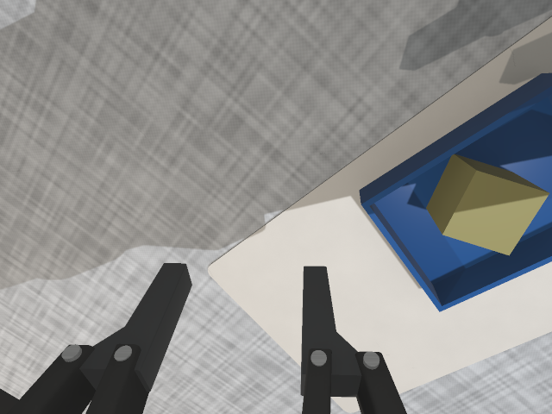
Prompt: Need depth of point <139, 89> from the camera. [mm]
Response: 231 millimeters

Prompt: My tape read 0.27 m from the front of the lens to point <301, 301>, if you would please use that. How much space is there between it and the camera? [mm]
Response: 270 millimeters

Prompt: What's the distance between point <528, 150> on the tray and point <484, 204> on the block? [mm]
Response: 60 millimeters

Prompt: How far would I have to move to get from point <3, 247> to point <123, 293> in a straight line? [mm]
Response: 117 millimeters

